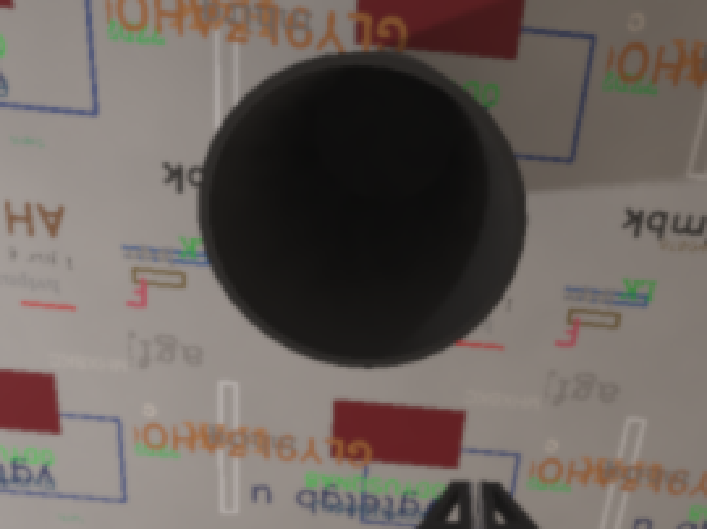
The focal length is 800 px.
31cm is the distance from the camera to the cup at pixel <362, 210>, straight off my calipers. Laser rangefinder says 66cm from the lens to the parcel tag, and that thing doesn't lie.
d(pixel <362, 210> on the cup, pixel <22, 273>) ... 15cm
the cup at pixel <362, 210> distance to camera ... 31cm
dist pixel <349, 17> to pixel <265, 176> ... 8cm
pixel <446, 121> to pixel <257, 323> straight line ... 13cm
